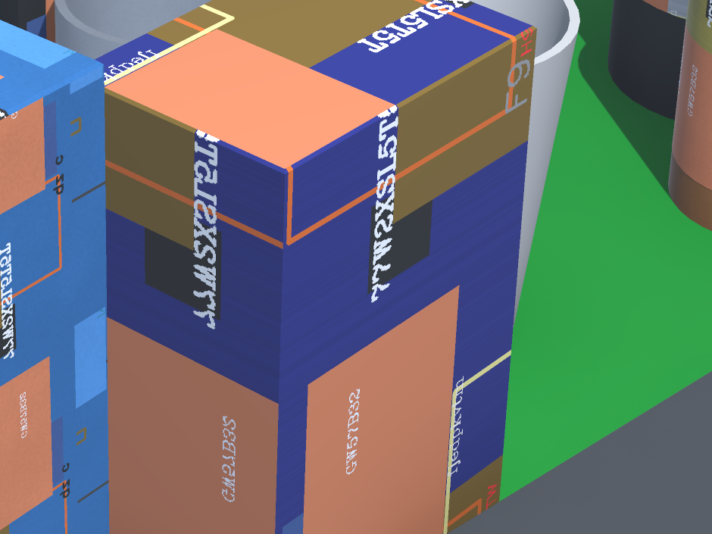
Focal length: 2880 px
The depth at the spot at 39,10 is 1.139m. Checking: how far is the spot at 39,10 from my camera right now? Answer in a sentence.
The distance from the camera to the spot at 39,10 is 1.139m.
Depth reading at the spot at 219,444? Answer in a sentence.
The camera is separated from the spot at 219,444 by 0.937m.
